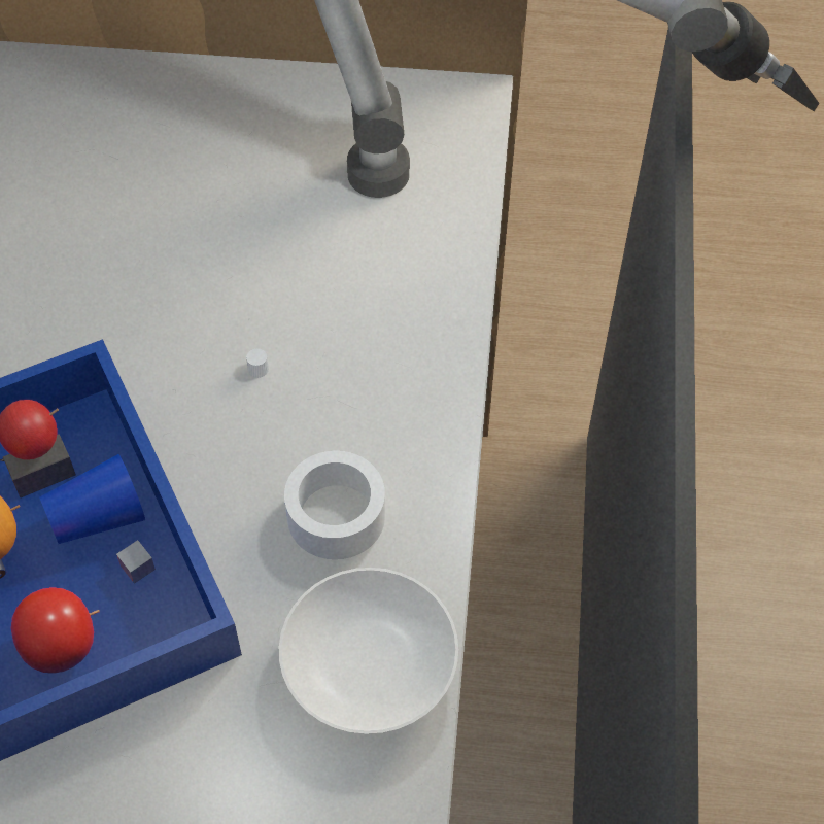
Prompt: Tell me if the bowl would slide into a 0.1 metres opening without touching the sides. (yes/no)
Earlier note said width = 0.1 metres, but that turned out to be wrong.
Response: No.

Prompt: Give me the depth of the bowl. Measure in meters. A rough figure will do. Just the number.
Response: 1.5

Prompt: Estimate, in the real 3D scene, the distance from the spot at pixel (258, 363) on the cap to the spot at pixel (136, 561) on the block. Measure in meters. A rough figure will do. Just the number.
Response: 0.3

